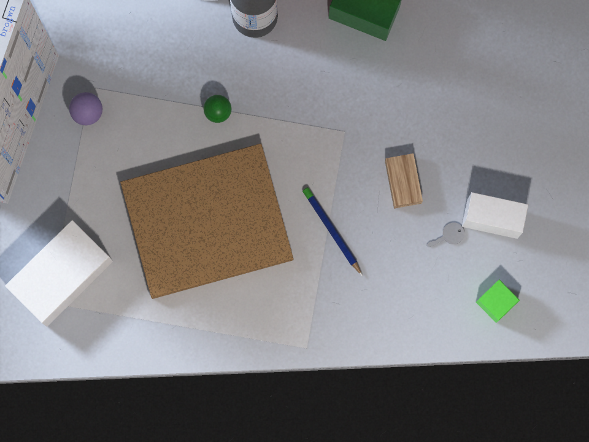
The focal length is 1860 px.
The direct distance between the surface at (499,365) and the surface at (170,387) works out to 0.58 m.
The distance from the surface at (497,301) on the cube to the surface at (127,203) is 0.49 m.
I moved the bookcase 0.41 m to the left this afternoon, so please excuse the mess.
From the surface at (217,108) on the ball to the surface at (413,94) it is 0.26 m.
